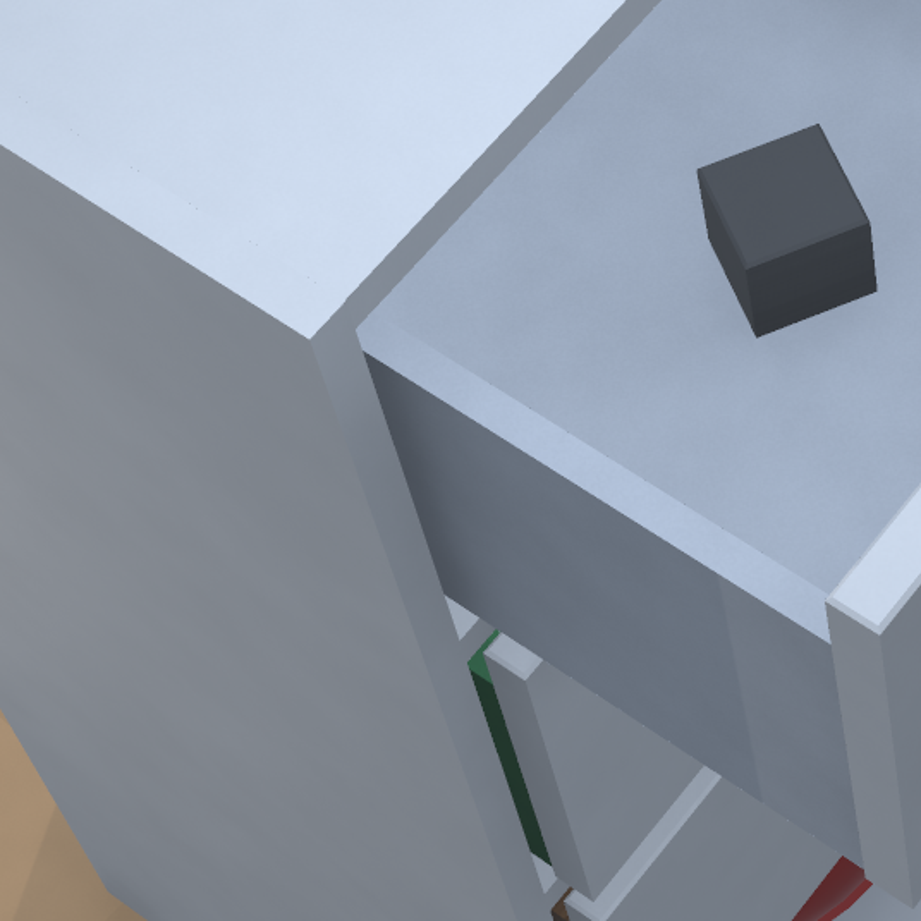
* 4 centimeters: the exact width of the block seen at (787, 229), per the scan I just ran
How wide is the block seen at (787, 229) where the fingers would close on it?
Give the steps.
Actual span ≈ 4.0 cm (as stated)
No estimate is needed, so the answer is 4.0 cm.
